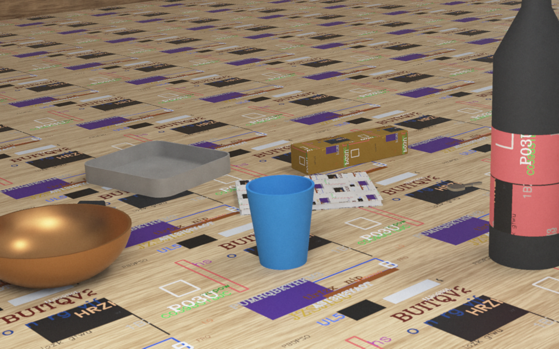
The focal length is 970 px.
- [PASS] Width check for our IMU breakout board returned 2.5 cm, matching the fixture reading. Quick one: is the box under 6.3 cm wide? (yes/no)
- Yes.
